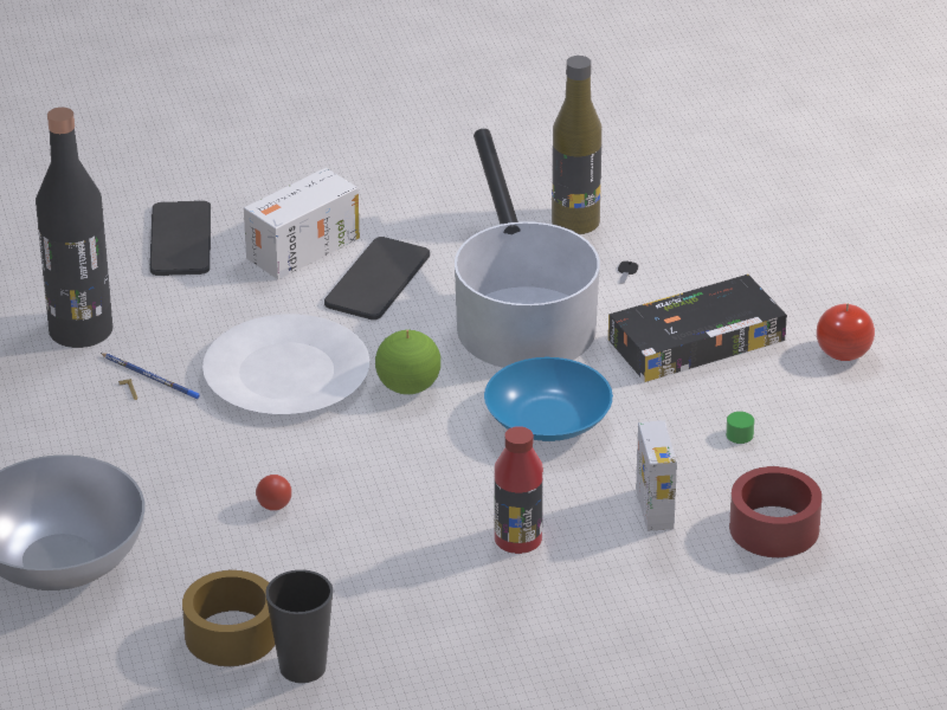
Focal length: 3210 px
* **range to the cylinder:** 361 cm
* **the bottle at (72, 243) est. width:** 7 cm
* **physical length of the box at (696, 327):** 20 cm
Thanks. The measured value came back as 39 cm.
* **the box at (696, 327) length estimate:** 39 cm
